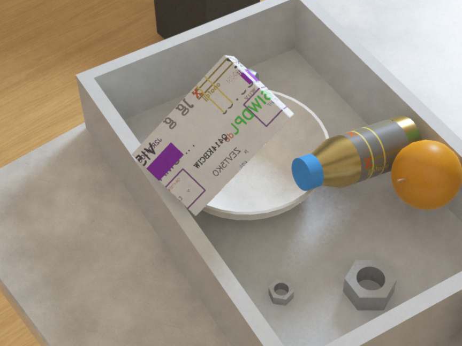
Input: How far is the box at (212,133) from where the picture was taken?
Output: Roughly 746 millimeters from the viewpoint.
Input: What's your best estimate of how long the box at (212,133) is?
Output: Roughly 119 millimeters at its longest.
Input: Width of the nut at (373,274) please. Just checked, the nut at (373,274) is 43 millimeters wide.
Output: I'll go with the given 43 millimeters.
